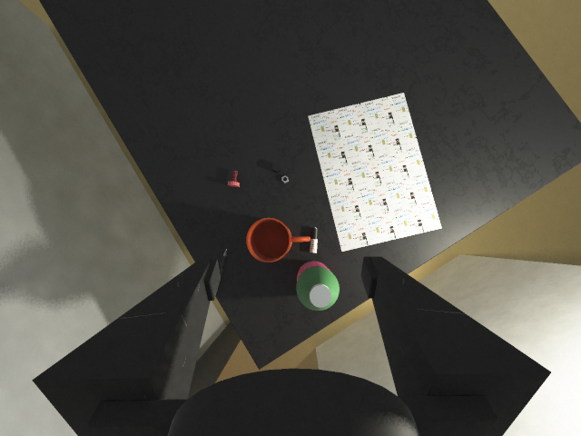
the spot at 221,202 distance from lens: 60.1 cm
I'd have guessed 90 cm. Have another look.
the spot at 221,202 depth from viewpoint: 60.1 cm
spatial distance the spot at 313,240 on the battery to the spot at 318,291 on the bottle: 19.4 cm
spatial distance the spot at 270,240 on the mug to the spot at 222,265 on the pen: 11.1 cm
